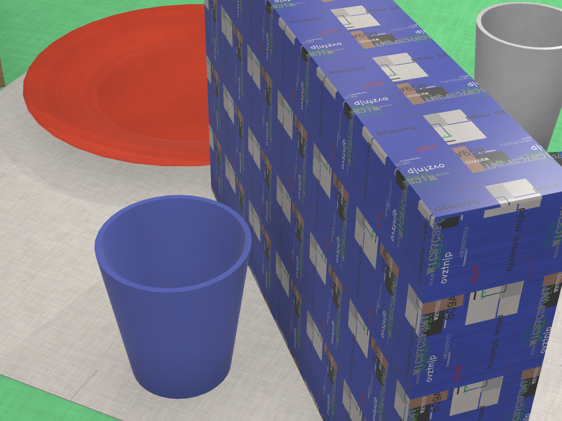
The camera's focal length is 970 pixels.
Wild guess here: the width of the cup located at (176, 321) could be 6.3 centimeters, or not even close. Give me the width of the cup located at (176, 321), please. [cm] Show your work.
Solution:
Depth ≈ 48.4 cm
Endpoints: (114, 315), (245, 273)
Size in the image = √((245 − 114)² + (315 − 273)²) = 138 px
Real size = depth × size in the image ÷ focal length = 48.4 × 138 ÷ 970 = 6.9 cm
